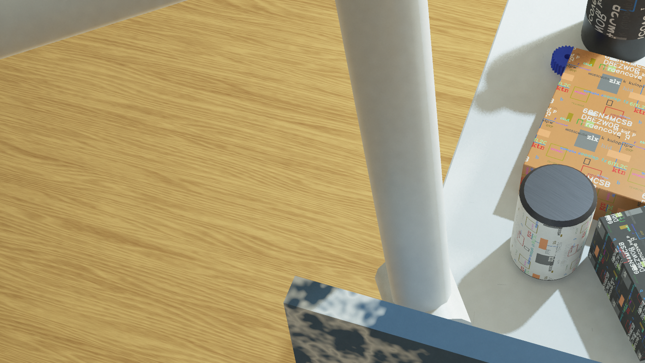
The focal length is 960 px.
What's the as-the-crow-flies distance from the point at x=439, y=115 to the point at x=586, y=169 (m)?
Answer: 0.972 m.
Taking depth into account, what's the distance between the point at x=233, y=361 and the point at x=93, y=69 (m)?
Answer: 0.788 m.
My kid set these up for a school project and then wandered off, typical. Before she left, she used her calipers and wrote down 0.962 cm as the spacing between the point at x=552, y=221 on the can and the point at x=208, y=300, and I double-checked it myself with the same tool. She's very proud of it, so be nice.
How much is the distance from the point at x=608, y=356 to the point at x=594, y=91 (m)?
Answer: 0.299 m.
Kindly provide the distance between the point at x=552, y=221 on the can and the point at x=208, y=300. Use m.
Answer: About 0.962 m, going by the photo. Is 0.962 cm a typo?
